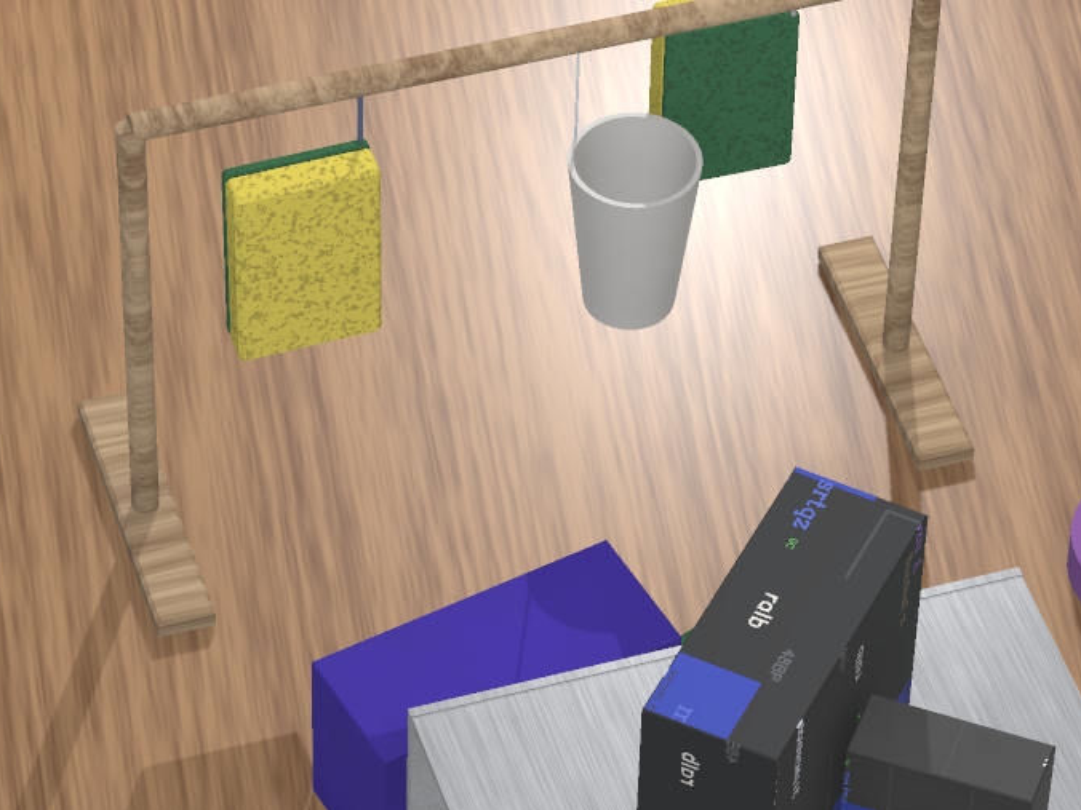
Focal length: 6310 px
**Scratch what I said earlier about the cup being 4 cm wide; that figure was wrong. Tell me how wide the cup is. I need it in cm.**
Roughly 6 cm.

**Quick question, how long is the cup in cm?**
Roughly 11 cm.

